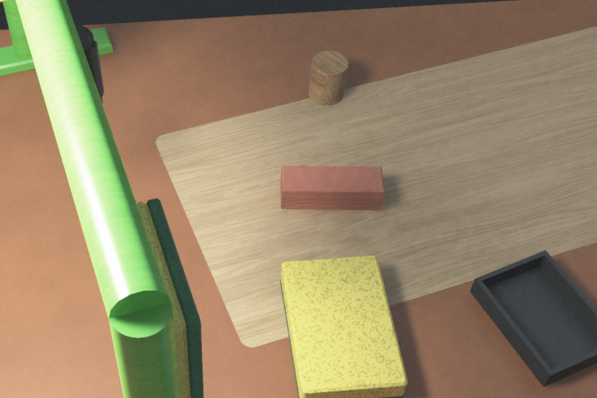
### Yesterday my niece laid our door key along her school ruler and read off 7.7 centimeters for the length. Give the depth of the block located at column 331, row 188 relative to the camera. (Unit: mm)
719 millimetres.

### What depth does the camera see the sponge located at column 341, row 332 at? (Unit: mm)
636 millimetres.

